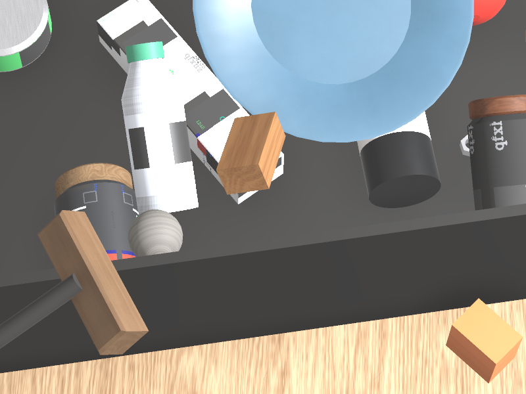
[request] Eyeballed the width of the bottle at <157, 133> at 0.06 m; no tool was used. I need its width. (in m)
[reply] Around 0.05 m across.
